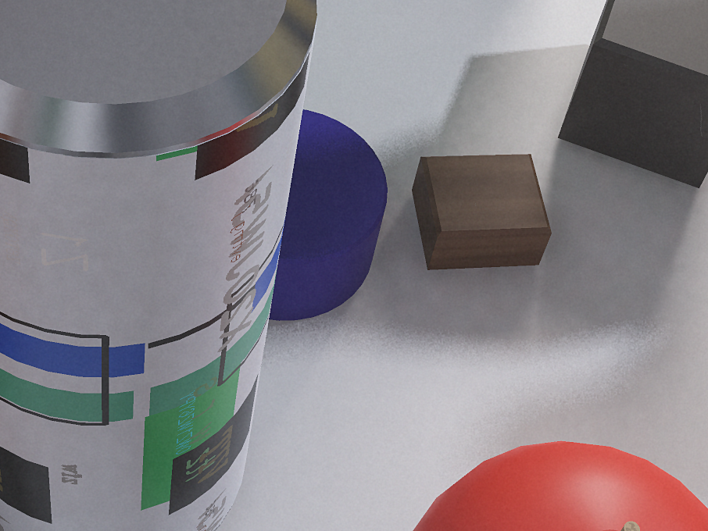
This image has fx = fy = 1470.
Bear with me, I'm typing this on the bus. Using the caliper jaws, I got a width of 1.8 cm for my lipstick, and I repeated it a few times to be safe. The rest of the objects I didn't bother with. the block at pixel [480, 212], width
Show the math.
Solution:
Distance ≈ 32.8 cm
Edge pixels: (417, 213), (545, 208)
Apparent span = √((545 - 417)² + (213 - 208)²) = 128 px
Physical span = distance × apparent span / focal length = 32.8 × 128 / 1470 = 2.9 cm
